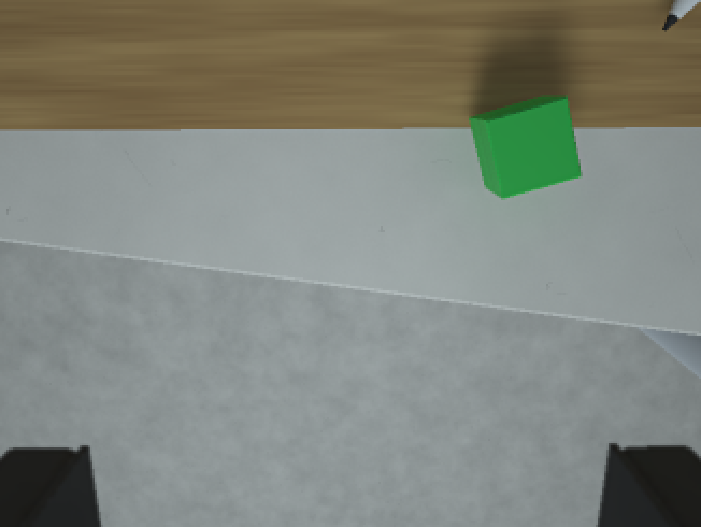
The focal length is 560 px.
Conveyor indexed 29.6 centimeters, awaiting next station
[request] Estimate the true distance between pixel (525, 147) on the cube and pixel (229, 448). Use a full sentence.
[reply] Going straight from pixel (525, 147) on the cube to pixel (229, 448) covers 125 centimeters.
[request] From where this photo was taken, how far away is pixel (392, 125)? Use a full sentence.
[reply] The z-distance from the camera to pixel (392, 125) is 23.8 centimeters.
